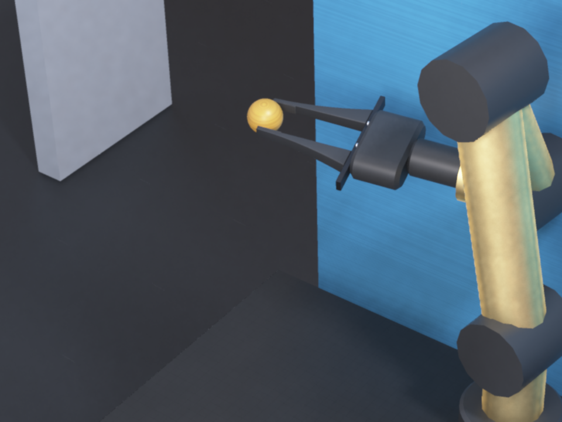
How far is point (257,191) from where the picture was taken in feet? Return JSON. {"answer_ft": 11.9}
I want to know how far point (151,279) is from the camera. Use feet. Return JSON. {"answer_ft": 11.1}
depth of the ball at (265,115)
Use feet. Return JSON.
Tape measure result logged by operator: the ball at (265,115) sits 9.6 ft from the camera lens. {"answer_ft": 9.6}
